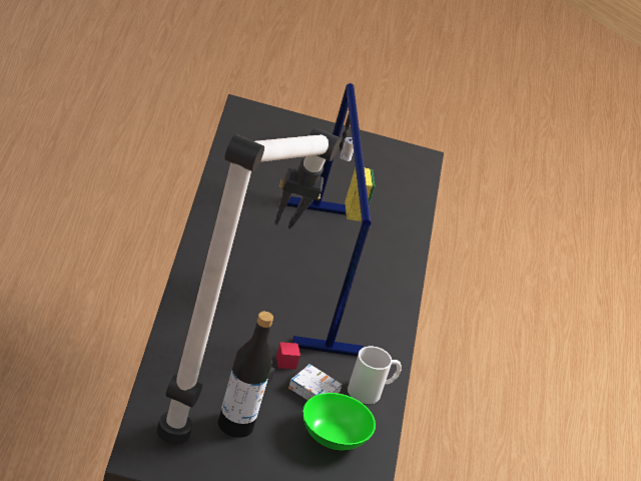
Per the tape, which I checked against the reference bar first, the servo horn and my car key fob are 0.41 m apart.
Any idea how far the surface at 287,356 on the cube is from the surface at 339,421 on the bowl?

Straight line: 0.19 m.

